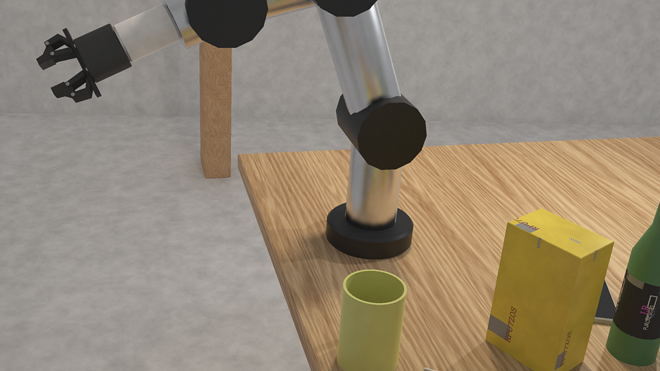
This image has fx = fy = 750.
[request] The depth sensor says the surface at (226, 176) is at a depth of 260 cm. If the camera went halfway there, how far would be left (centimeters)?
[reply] 130 cm
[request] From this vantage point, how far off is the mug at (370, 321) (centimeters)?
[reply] 73 cm
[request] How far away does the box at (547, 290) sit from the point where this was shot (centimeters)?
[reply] 75 cm
